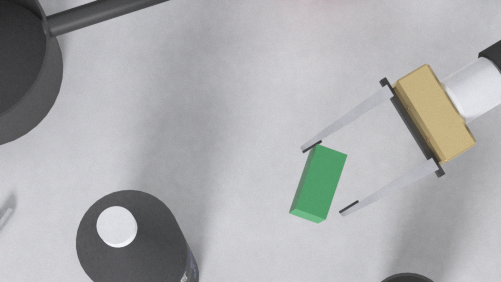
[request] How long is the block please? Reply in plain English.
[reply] The span of the block along its longest direction is 7 cm.
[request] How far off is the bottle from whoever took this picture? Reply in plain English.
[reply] The depth of the bottle is 103.7 cm.
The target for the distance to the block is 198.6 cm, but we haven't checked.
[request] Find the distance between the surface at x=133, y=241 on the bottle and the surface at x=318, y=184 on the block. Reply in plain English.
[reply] The vector from the surface at x=133, y=241 on the bottle to the surface at x=318, y=184 on the block has a length of 22.4 cm.
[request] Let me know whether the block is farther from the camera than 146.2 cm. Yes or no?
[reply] no
